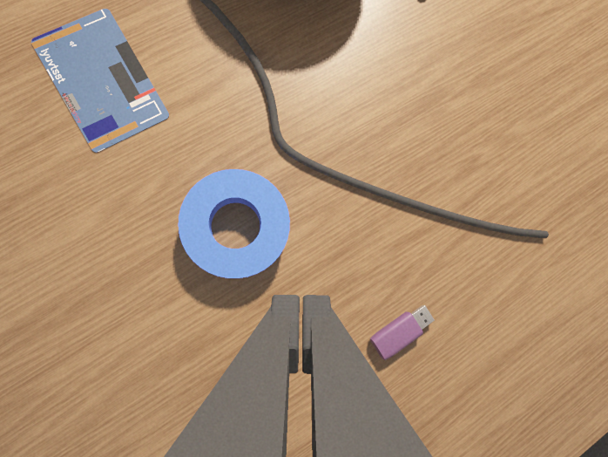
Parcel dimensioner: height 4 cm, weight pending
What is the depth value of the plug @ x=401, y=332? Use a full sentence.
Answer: The camera is separated from the plug @ x=401, y=332 by 26.7 cm.
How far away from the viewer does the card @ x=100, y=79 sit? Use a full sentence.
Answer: The depth at the card @ x=100, y=79 is 26.8 cm.
